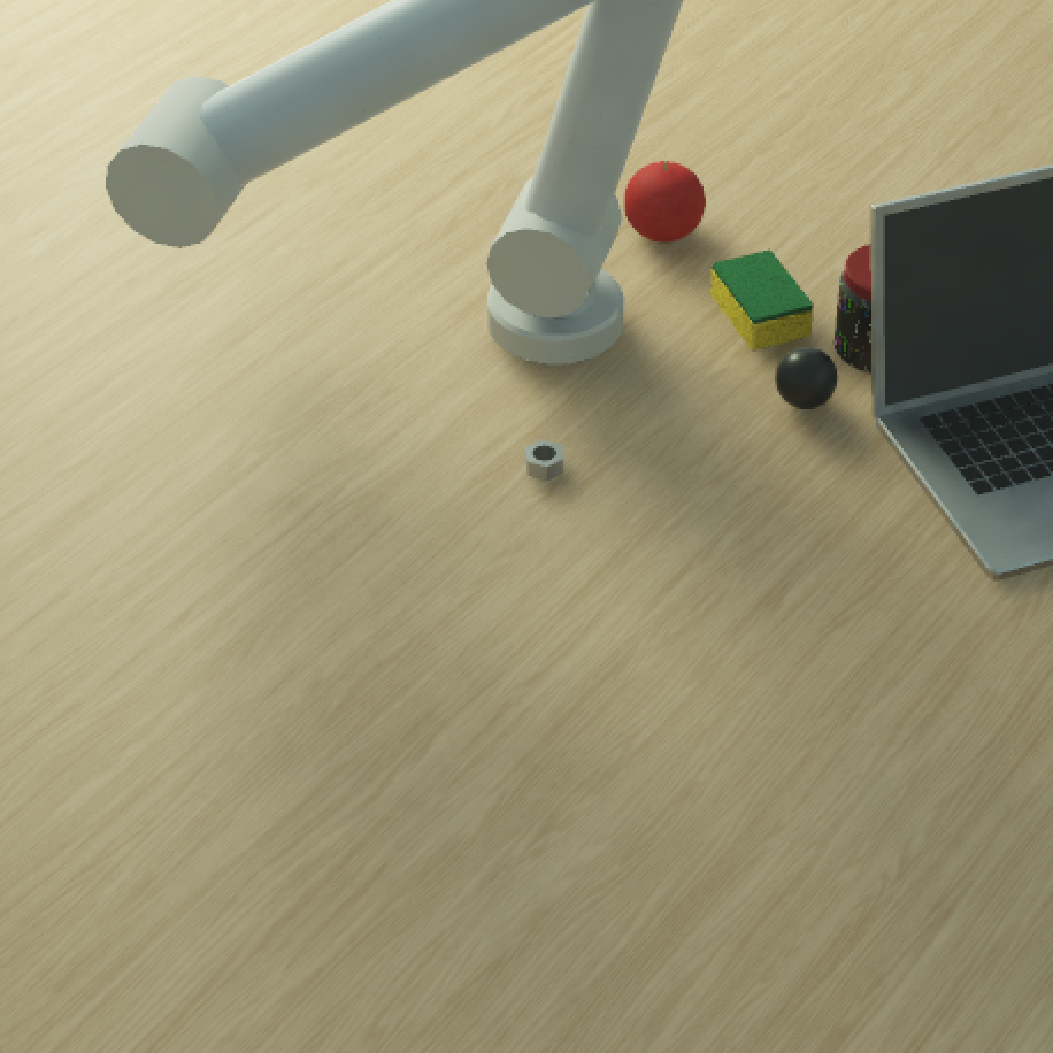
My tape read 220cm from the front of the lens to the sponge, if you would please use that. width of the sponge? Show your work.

Distance from the camera ≈ 220.0 cm (from the question)
Opposite edges: (732, 320), (789, 278)
Apparent span = sqrt((789 - 732)^2 + (320 - 278)^2) = 71 px
Focal length ≈ 2320 px
Real span = distance from the camera * apparent span / focal length = 220.0 * 71 / 2320 = 6.7 cm
